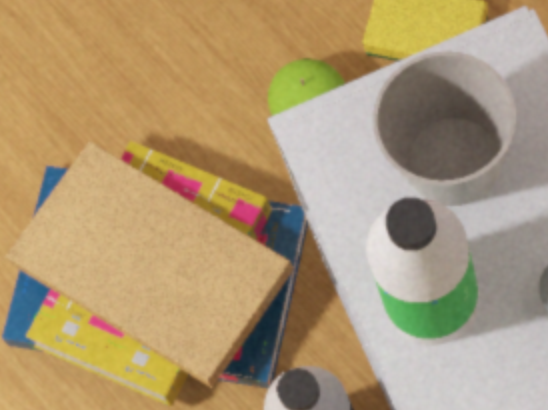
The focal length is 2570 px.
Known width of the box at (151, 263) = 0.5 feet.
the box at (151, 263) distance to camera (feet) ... 8.8
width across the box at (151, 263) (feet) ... 0.5
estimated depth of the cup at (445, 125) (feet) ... 7.6
